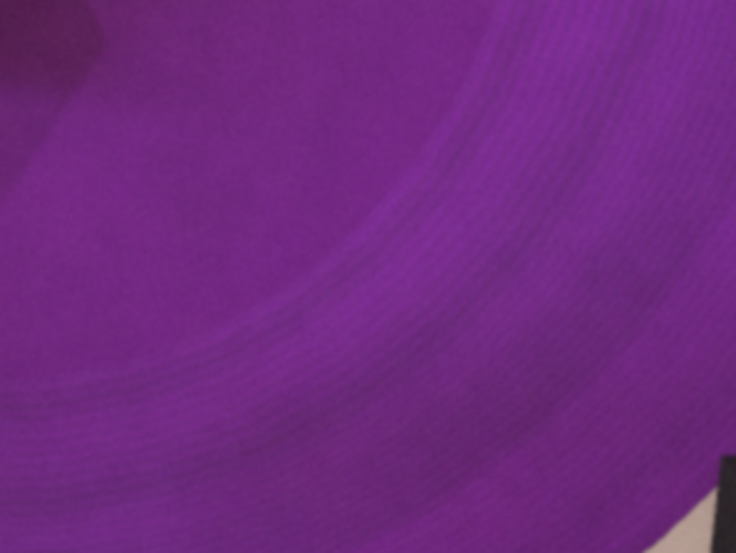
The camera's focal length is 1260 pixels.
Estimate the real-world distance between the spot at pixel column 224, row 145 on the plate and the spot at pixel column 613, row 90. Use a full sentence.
Going straight from the spot at pixel column 224, row 145 on the plate to the spot at pixel column 613, row 90 covers 0.052m.
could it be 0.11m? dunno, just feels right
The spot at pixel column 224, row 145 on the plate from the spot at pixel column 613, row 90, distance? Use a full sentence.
In the real scene, the spot at pixel column 224, row 145 on the plate and the spot at pixel column 613, row 90 are separated by 0.052m, point to point.
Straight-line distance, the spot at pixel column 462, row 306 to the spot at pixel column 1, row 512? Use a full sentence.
The direct distance between the spot at pixel column 462, row 306 and the spot at pixel column 1, row 512 works out to 0.075m.
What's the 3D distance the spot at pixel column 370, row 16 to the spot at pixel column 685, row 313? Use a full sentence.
Measured point to point, the spot at pixel column 370, row 16 and the spot at pixel column 685, row 313 are 0.057m apart.
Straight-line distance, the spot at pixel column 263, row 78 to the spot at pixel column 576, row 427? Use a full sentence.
A straight line from the spot at pixel column 263, row 78 to the spot at pixel column 576, row 427 would be 0.064m long.
